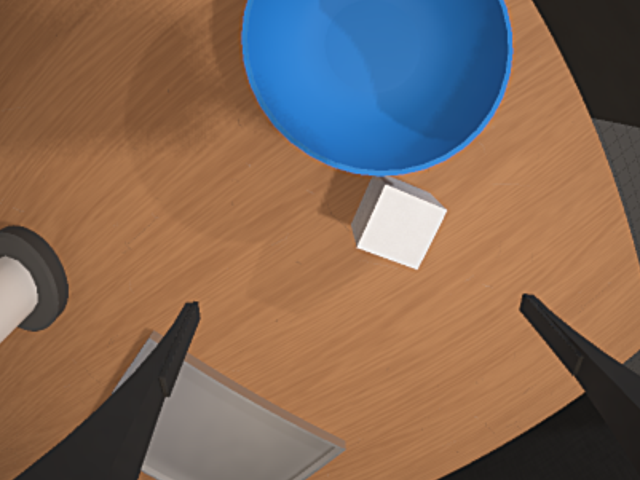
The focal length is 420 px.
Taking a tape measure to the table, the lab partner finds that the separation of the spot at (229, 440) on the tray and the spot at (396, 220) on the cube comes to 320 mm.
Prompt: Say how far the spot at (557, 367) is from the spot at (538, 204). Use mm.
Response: 206 mm

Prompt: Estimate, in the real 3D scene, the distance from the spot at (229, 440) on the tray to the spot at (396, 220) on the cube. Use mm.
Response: 320 mm

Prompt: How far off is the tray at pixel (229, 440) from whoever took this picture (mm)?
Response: 429 mm

